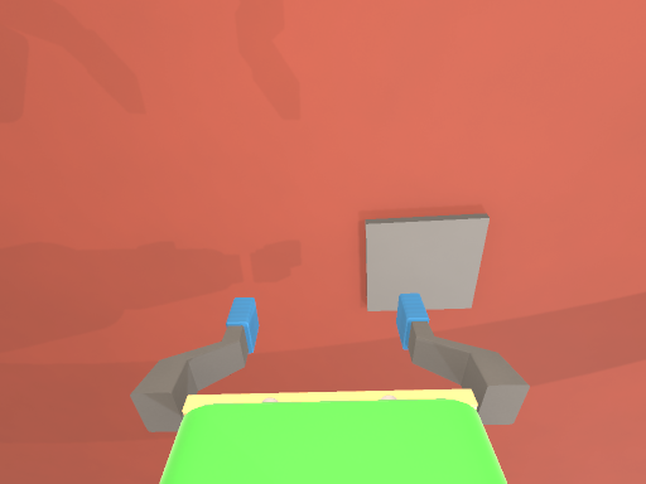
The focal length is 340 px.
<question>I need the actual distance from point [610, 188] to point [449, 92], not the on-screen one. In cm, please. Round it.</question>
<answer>Measured point to point, point [610, 188] and point [449, 92] are 11 centimeters apart.</answer>
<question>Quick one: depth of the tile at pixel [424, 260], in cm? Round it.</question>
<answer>The distance between the lens and the tile at pixel [424, 260] is 21 centimeters.</answer>
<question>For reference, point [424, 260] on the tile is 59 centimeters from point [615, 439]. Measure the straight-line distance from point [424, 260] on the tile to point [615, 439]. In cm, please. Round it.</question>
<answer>The vector from point [424, 260] on the tile to point [615, 439] has a length of 59 centimeters.</answer>
